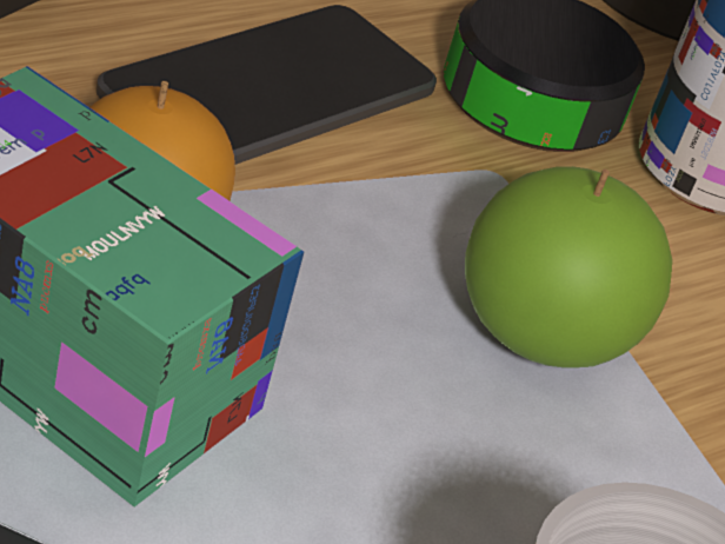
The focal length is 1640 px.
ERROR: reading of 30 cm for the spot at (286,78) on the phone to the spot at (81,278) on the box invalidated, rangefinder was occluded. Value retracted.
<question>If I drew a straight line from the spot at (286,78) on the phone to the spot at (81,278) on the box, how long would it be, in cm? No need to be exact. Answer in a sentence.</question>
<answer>From the spot at (286,78) on the phone to the spot at (81,278) on the box it is 24 cm.</answer>
